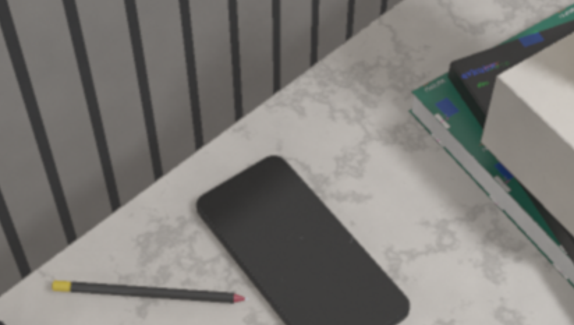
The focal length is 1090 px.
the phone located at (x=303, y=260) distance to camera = 26.8 inches
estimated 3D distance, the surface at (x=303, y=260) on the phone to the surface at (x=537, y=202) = 5.9 inches
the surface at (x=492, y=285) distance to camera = 26.8 inches
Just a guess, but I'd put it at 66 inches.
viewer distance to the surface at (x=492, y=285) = 26.8 inches
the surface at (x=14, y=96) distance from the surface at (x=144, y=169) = 8.6 inches
